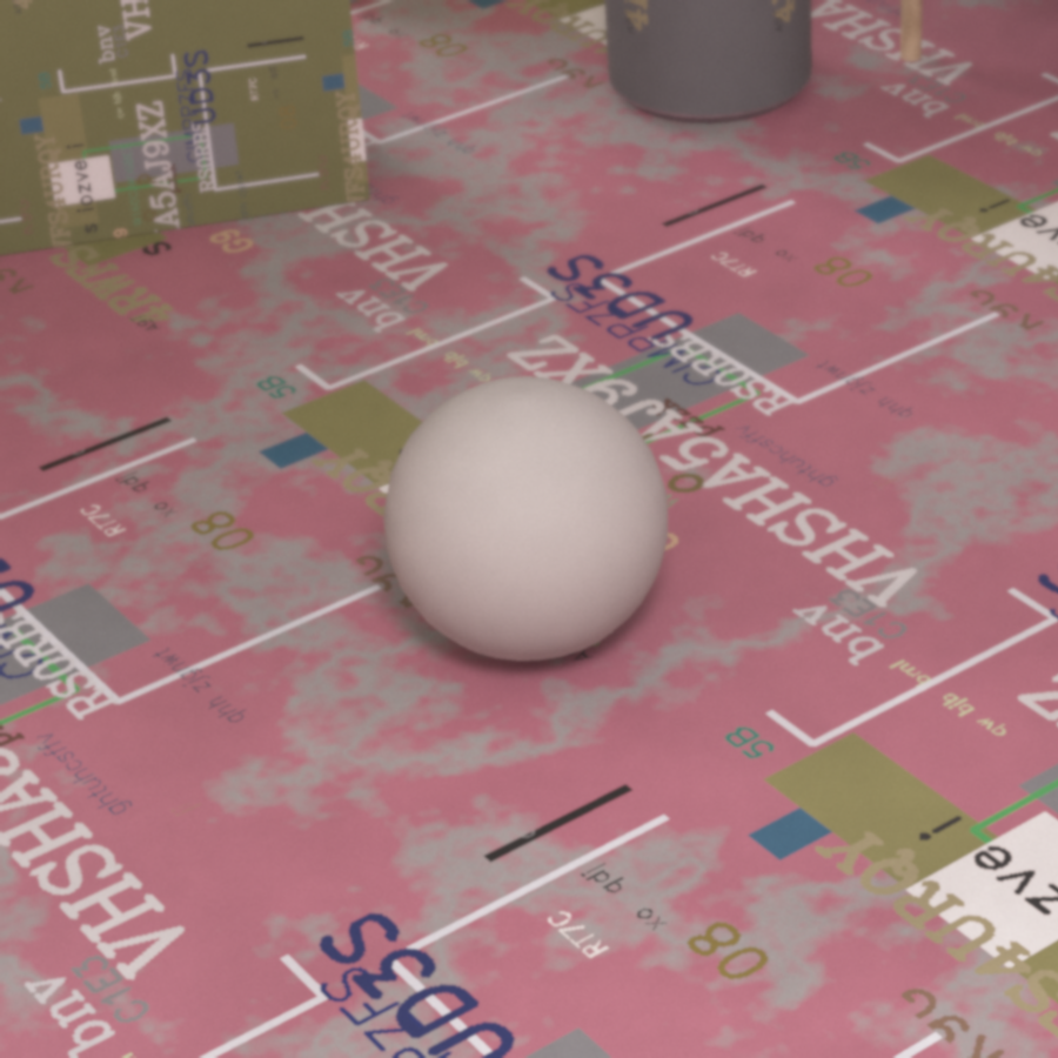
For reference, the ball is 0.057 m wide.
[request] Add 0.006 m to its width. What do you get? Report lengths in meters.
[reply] 0.063 m
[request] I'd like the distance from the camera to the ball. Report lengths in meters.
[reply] 0.586 m
